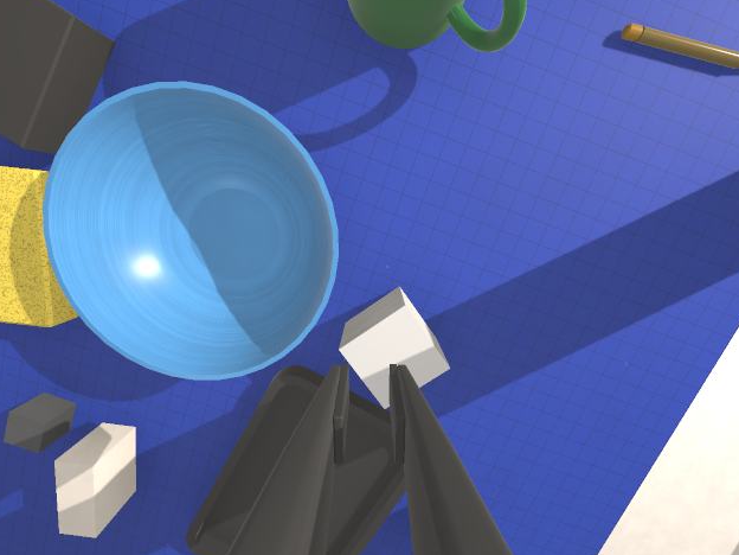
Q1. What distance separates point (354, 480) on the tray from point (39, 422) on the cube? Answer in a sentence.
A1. Taking depth into account, point (354, 480) on the tray and point (39, 422) on the cube are 9.5 inches apart.

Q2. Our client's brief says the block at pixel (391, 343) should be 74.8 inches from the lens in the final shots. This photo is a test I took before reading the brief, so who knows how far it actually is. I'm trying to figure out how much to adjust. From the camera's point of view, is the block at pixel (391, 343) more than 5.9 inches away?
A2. yes

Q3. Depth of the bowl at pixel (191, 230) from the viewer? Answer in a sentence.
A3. Measured from the camera, the bowl at pixel (191, 230) is 9.4 inches away.

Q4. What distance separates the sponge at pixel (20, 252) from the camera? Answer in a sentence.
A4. The camera sees the sponge at pixel (20, 252) at a depth of 8.6 inches.

